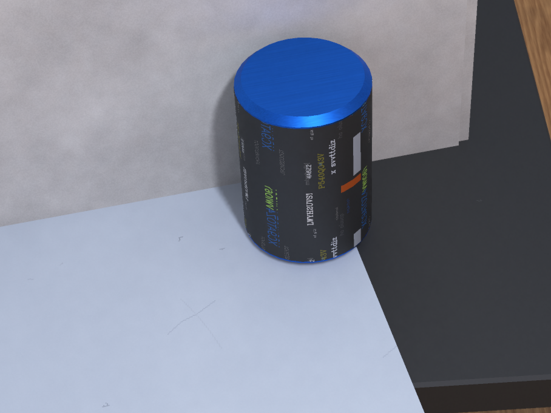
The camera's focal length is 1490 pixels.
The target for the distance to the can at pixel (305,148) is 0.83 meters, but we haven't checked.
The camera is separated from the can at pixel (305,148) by 0.777 meters.
